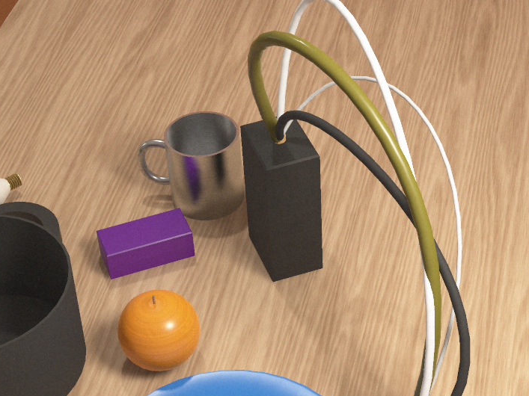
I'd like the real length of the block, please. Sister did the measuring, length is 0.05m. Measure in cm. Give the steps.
Real size = 5.0 cm (as stated)
No estimate is needed, so the answer is 5.0 cm.
